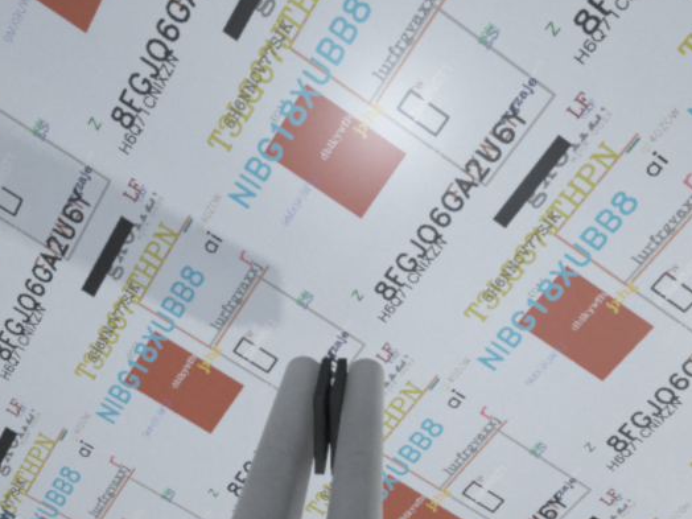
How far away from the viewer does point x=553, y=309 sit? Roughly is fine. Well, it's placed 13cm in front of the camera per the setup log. 13cm.
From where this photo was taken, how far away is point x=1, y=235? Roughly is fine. 14cm.
